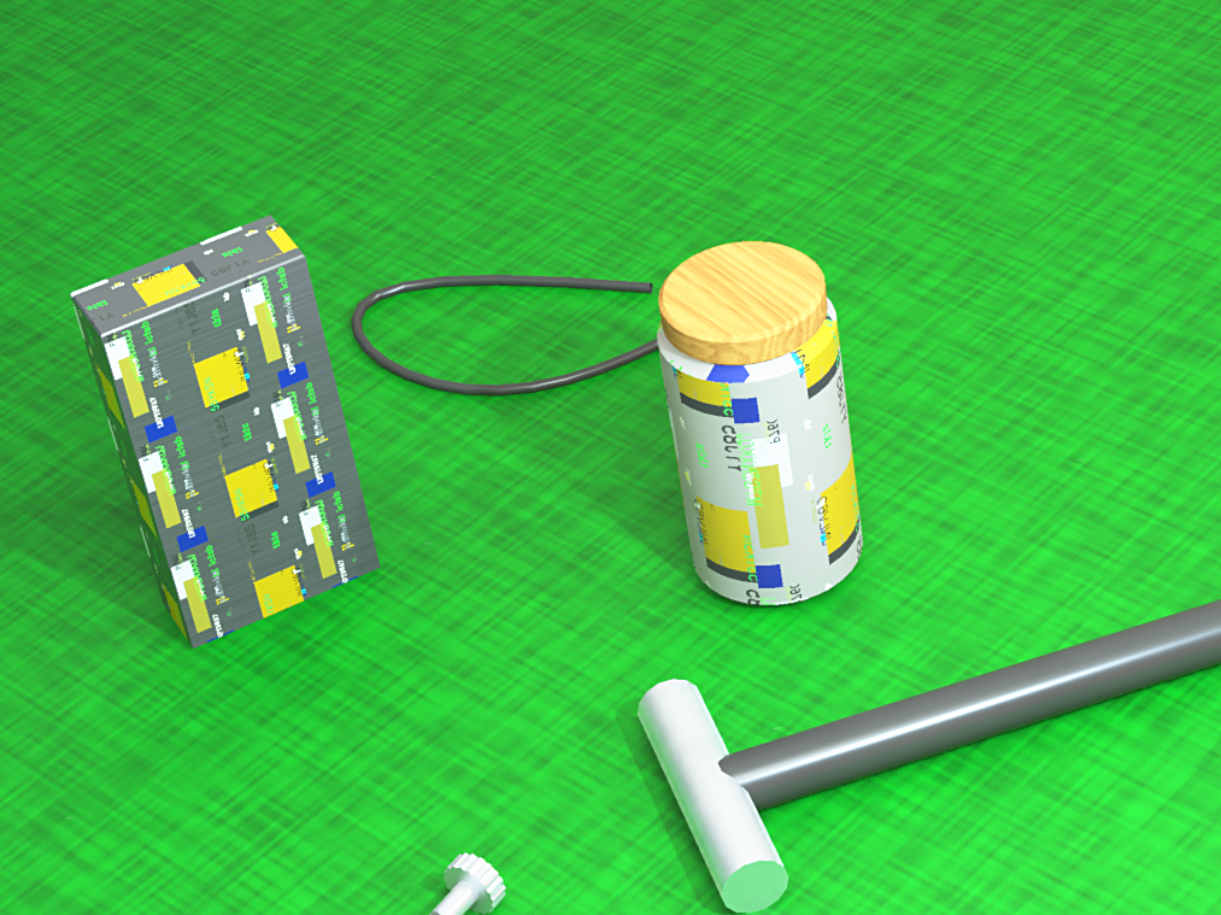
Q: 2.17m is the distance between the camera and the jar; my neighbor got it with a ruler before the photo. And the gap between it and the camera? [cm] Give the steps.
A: Distance from the camera ≈ 217.0 cm, as given
So the depth is 217.0 cm.
